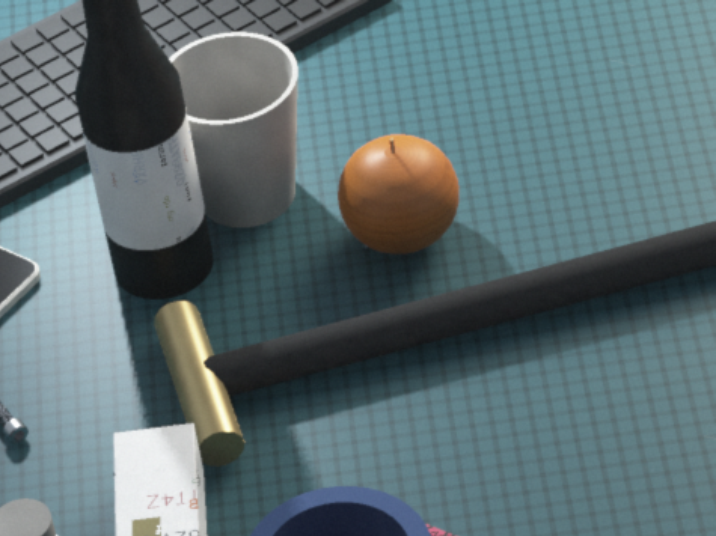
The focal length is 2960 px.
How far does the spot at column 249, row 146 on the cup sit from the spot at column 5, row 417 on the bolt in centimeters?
21 centimeters.
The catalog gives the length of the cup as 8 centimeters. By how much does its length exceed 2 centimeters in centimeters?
6 centimeters.
